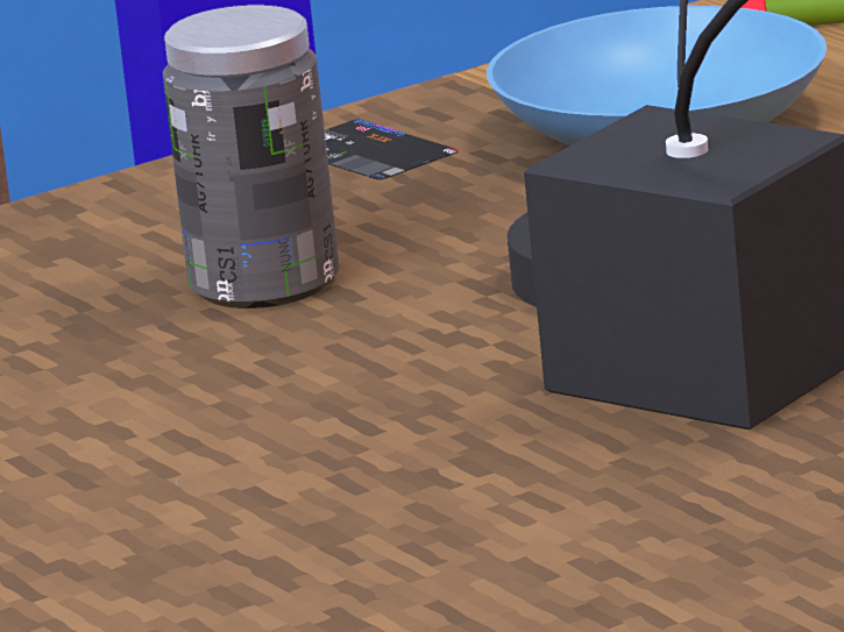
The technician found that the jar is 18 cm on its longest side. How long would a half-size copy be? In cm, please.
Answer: 9
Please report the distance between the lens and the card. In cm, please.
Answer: 335
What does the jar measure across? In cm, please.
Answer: 9
